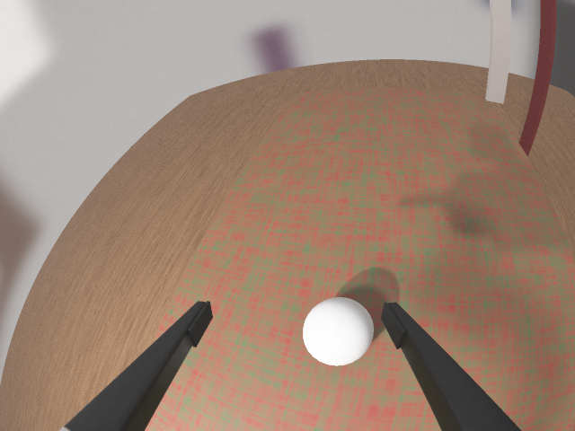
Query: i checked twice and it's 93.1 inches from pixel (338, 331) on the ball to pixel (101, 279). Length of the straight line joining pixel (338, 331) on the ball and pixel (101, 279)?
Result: 93.1 inches
